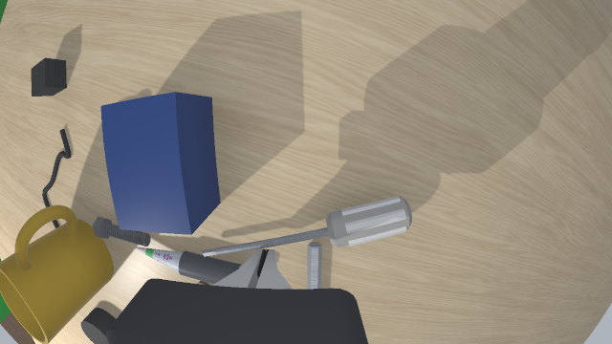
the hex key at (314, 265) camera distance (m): 0.16
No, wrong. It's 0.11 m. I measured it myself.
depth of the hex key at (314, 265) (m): 0.11
